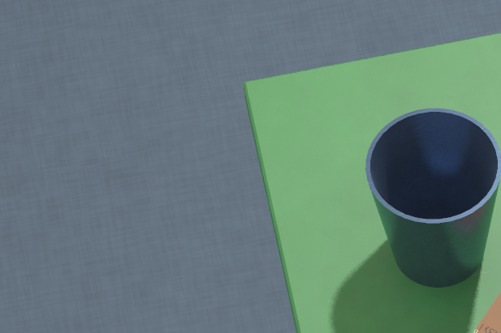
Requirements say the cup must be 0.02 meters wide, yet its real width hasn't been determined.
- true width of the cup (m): 0.09
